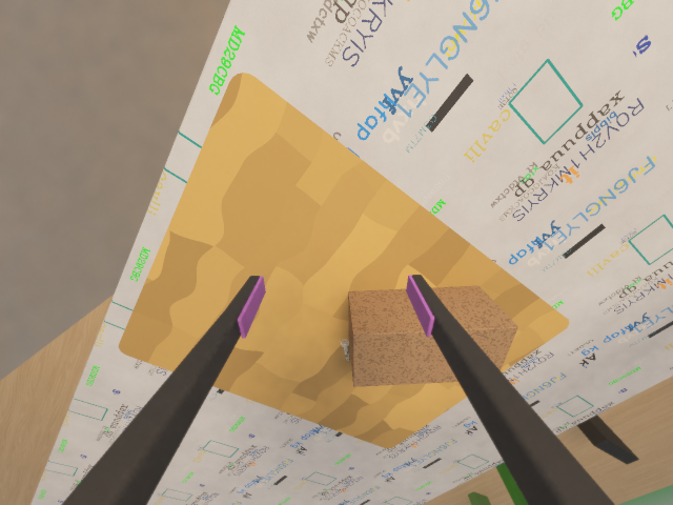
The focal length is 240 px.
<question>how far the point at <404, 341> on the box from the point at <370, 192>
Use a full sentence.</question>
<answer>The vector from the point at <404, 341> on the box to the point at <370, 192> has a length of 0.131 m.</answer>
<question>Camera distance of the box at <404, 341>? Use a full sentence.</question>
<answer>The box at <404, 341> is at a depth of 0.205 m.</answer>
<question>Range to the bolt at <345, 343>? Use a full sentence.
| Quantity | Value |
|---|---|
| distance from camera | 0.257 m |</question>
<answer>Measured from the camera, the bolt at <345, 343> is 0.257 m away.</answer>
